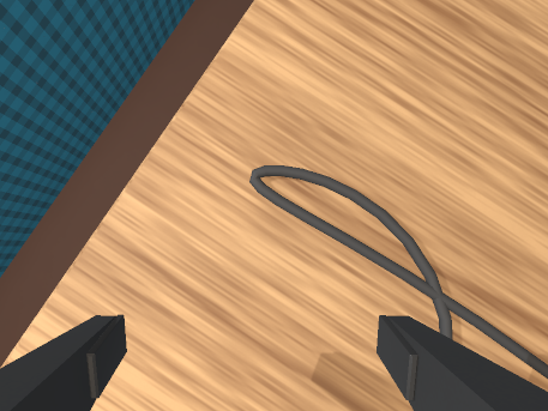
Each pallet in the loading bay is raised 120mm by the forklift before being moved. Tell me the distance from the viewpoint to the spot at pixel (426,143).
175mm

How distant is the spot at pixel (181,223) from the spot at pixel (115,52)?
606mm

